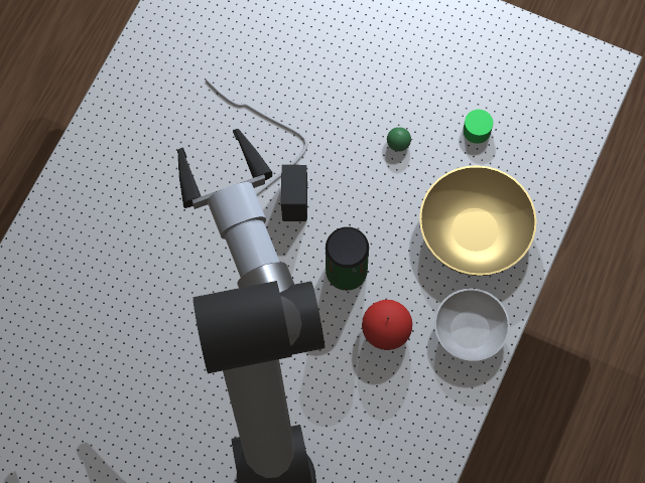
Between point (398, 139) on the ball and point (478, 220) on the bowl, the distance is 0.18 m.
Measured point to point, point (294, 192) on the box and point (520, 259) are 0.36 m apart.
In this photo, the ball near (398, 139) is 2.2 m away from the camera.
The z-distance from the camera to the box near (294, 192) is 2.13 m.
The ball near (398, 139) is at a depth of 2.2 m.
